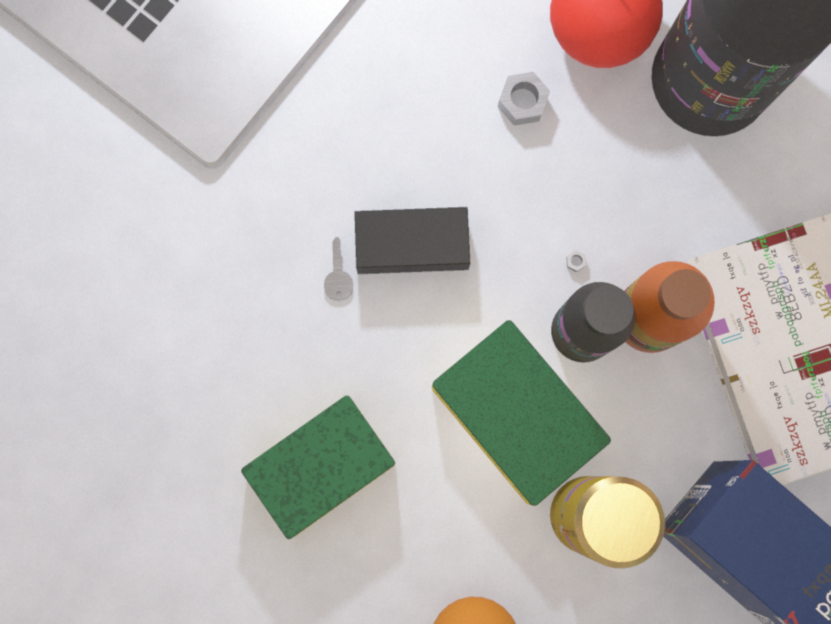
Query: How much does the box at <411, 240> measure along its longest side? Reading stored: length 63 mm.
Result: 63 mm
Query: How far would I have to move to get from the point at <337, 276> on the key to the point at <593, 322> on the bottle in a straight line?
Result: 164 mm
